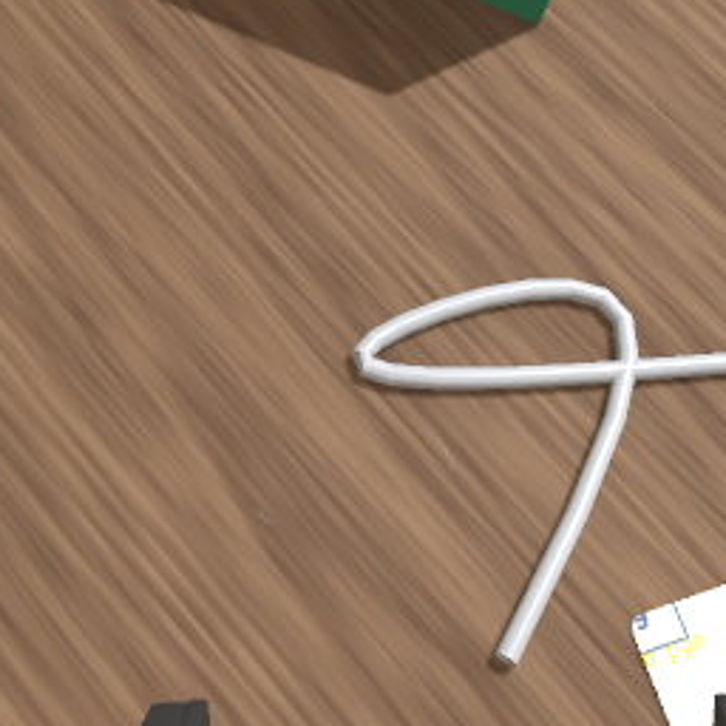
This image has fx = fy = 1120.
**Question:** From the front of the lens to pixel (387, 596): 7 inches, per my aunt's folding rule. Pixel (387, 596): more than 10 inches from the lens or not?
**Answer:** No

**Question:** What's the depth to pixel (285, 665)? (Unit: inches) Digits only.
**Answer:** 7

